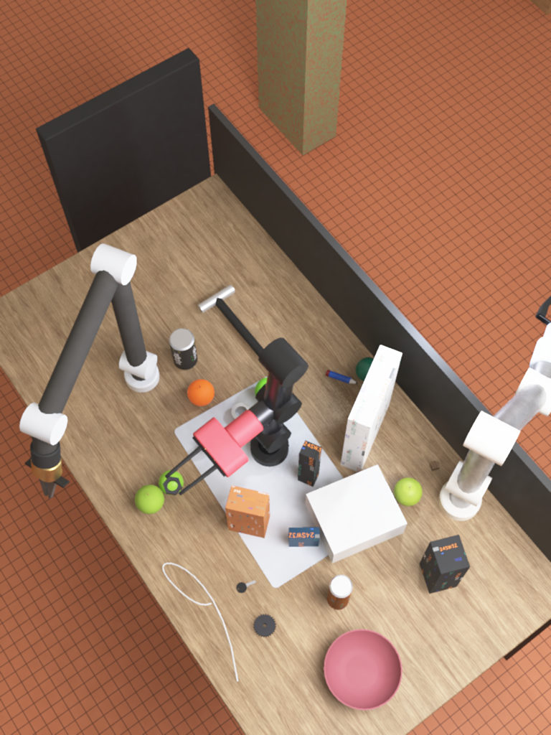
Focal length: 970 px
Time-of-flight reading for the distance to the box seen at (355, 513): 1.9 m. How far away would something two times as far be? 3.8 m.
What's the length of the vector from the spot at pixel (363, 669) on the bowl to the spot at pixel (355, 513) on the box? 0.29 m.
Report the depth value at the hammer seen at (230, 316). 2.15 m.
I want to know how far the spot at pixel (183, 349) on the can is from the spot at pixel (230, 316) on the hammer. 0.17 m.
